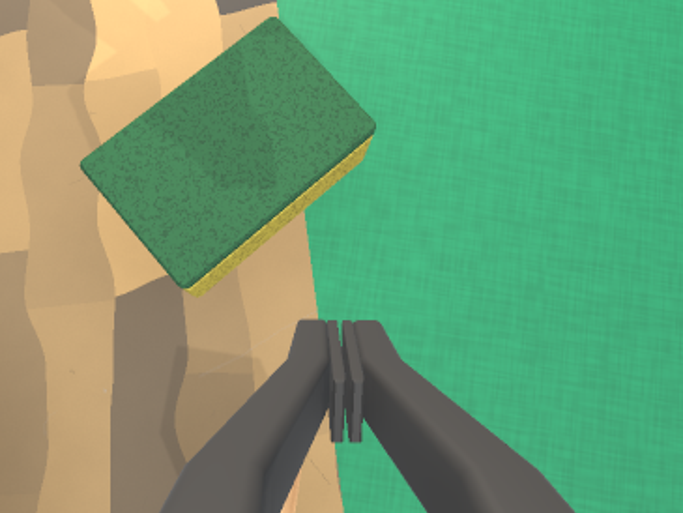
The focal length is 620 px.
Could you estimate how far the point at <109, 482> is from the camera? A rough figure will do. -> ~0.22 meters
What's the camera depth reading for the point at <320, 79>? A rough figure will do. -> ~0.21 meters
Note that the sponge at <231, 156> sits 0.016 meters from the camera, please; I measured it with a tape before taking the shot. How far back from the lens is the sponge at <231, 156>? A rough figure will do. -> That 0.016 meters doesn't fit this picture. I'd estimate 0.21 meters.
